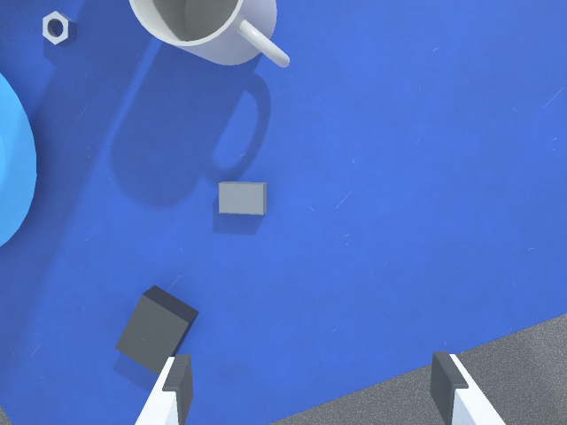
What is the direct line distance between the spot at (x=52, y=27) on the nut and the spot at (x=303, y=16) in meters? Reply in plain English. It's about 0.236 m.
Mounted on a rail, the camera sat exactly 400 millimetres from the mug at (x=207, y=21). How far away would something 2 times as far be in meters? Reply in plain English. That comes to 0.8 m.
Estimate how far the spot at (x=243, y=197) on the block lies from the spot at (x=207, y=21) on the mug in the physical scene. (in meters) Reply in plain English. It comes to 0.158 m.
